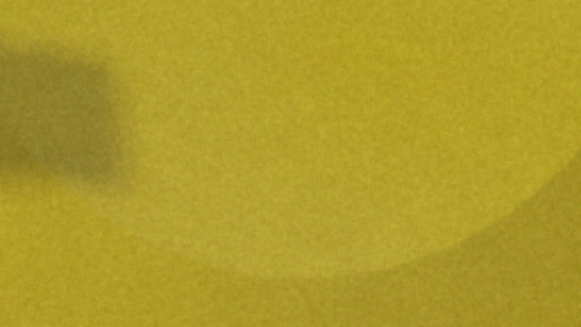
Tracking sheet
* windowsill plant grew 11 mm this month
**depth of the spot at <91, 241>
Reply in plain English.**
Estimated at 192 mm.

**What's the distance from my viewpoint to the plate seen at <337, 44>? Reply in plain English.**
The plate seen at <337, 44> sits about 172 mm away.

